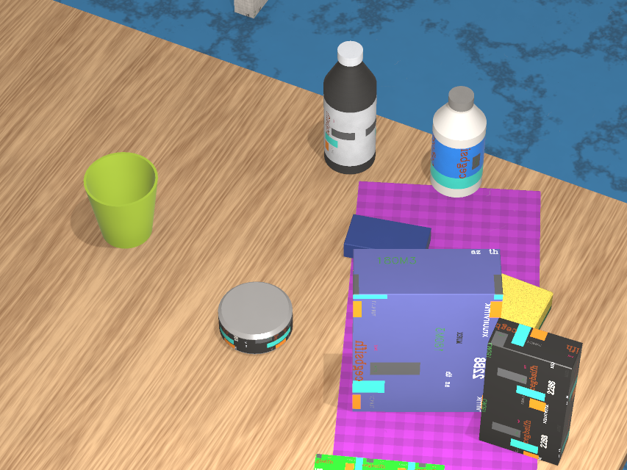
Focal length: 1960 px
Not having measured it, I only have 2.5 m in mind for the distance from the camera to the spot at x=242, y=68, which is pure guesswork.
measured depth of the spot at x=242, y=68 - 2.53 m
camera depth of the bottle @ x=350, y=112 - 2.33 m
